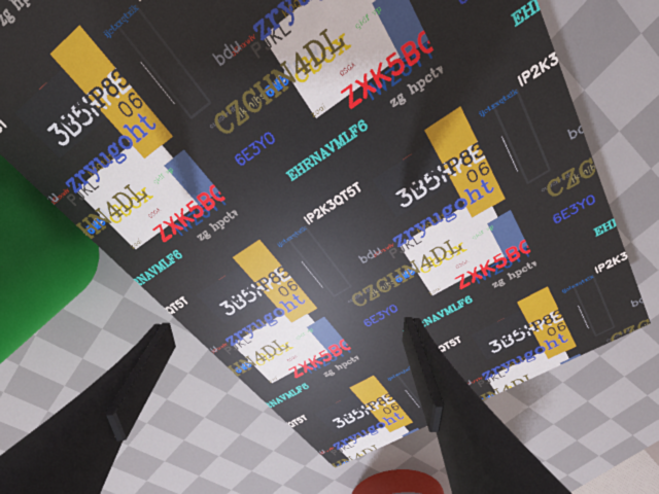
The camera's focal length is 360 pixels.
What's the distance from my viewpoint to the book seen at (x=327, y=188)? Approximately 130 millimetres
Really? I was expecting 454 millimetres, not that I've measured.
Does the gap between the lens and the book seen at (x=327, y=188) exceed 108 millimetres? Yes
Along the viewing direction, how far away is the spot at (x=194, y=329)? Approximately 155 millimetres
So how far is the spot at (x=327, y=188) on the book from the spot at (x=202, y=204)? Approximately 47 millimetres
